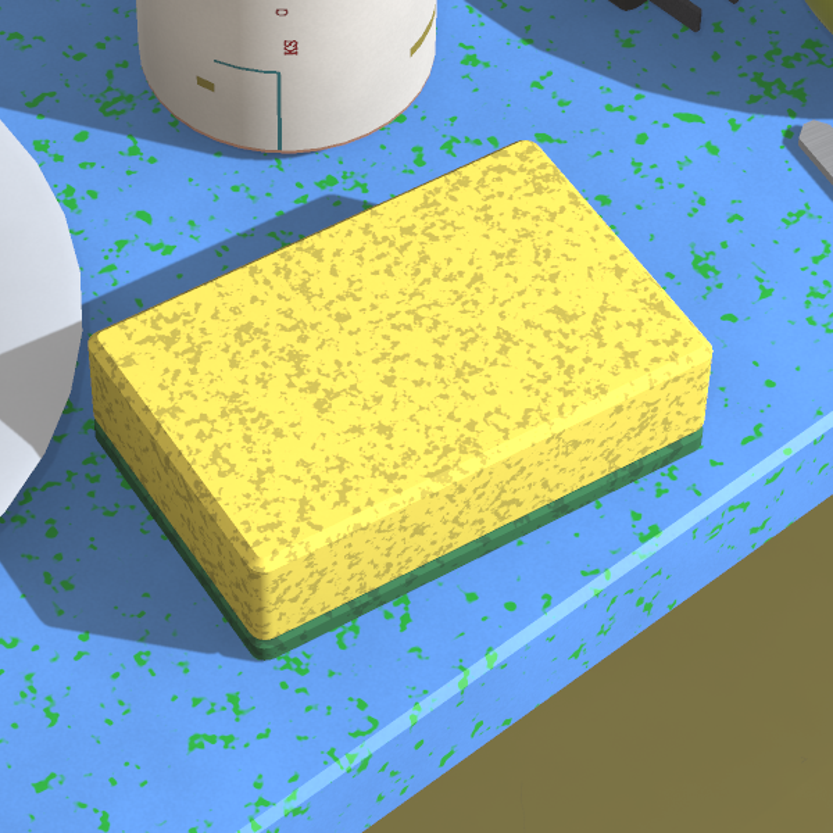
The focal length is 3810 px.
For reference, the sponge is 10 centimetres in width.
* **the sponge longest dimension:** 14.9 centimetres
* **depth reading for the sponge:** 100.7 centimetres
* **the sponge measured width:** 10 centimetres
